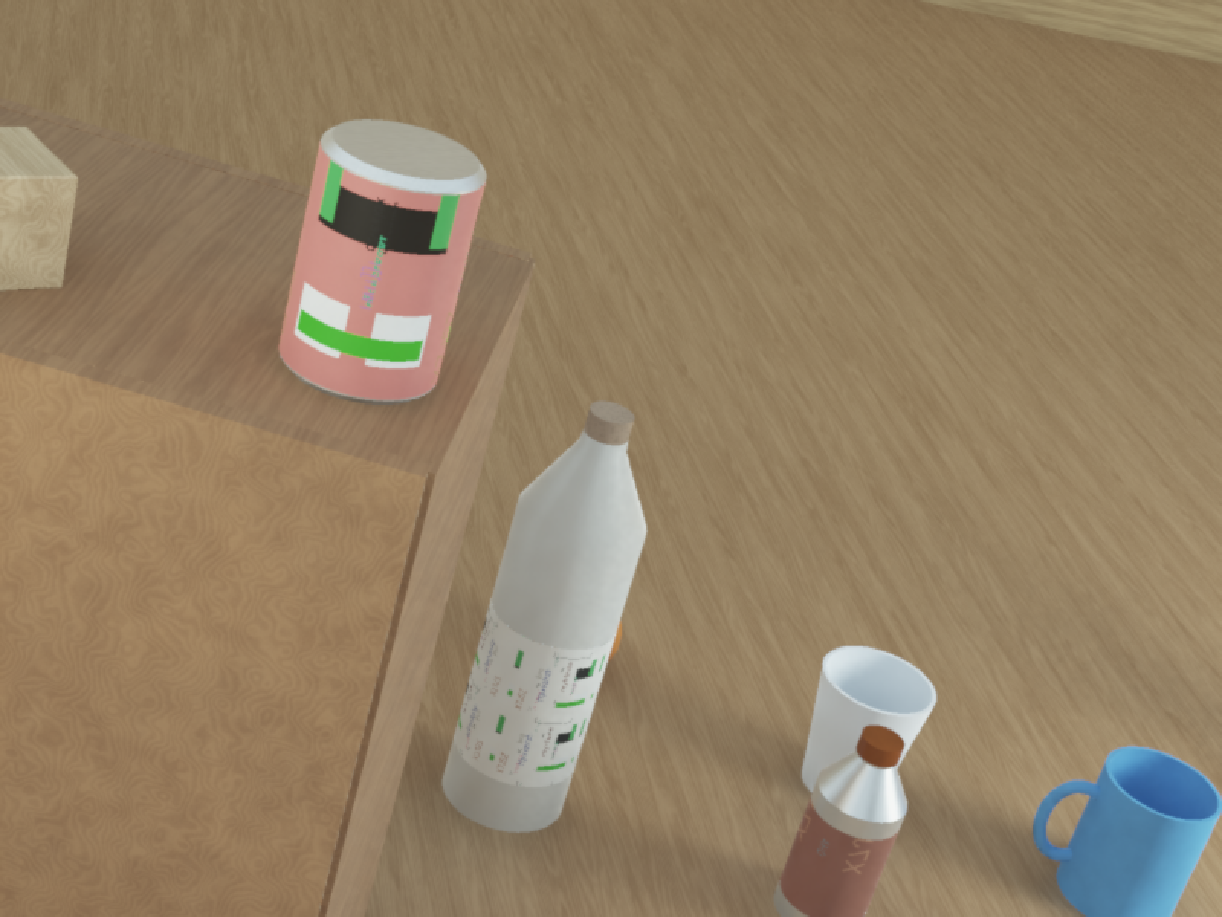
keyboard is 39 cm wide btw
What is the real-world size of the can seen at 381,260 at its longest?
12.6 cm
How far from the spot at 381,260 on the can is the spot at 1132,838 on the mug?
84.6 cm
